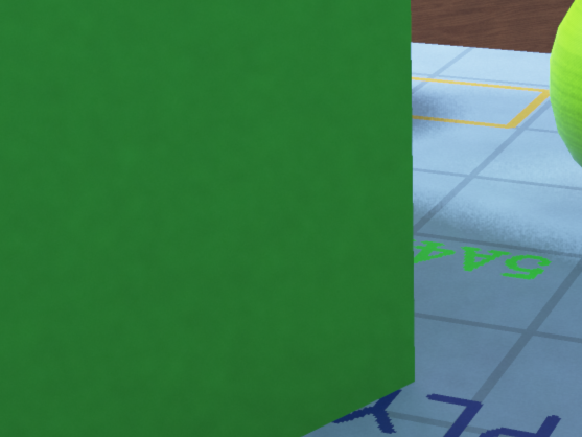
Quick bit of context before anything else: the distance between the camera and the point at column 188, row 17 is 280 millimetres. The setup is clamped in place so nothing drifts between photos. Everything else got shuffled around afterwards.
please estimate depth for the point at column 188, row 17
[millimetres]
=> 280
